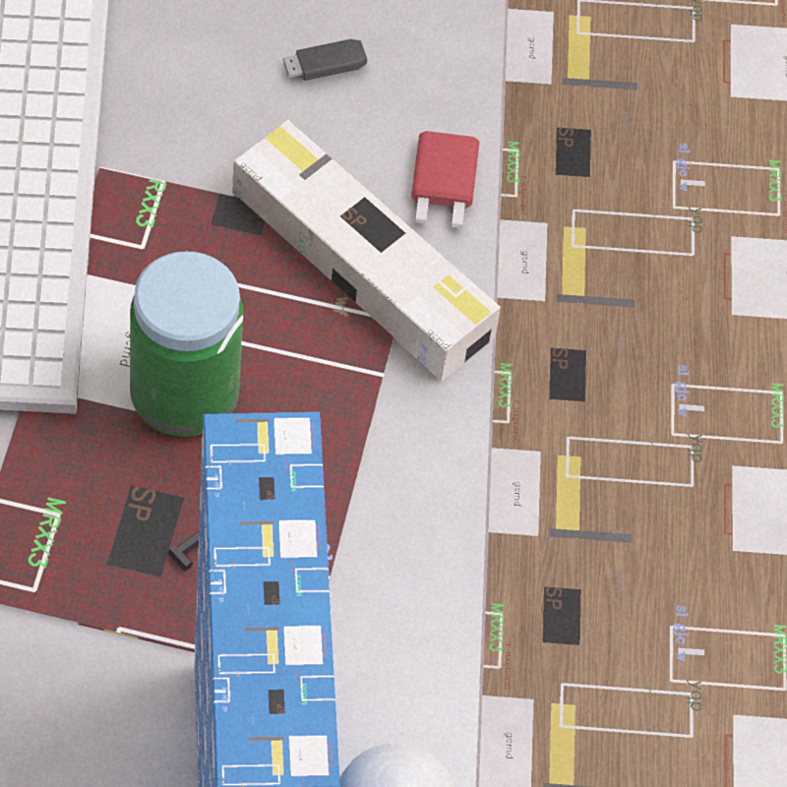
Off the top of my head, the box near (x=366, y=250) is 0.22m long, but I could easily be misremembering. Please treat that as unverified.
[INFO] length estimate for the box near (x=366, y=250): 0.19m
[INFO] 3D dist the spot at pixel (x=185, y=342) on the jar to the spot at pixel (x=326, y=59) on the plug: 0.3m
